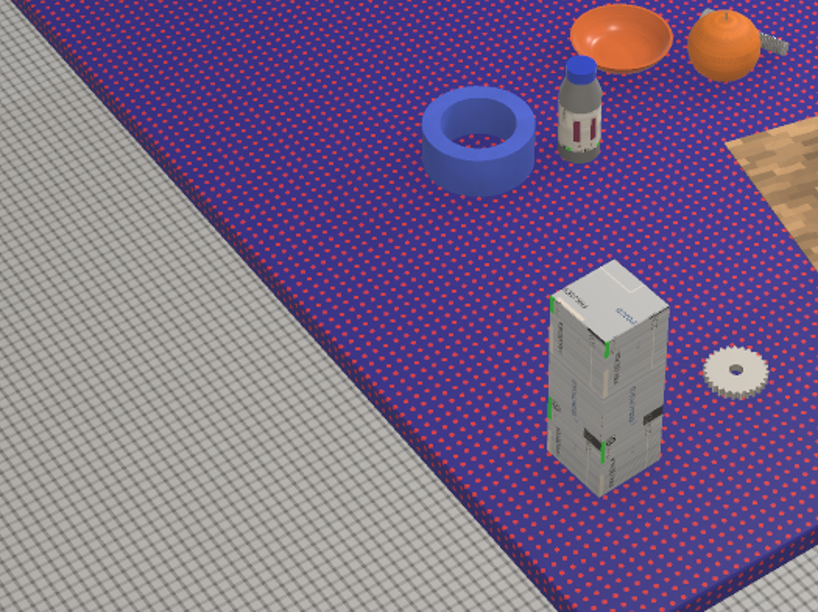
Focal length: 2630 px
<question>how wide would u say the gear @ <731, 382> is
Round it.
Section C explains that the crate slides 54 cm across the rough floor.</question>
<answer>6 cm</answer>
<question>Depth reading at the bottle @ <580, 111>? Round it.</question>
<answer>258 cm</answer>
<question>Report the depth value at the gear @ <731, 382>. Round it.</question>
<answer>240 cm</answer>
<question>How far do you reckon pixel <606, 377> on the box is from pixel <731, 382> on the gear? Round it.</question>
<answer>23 cm</answer>
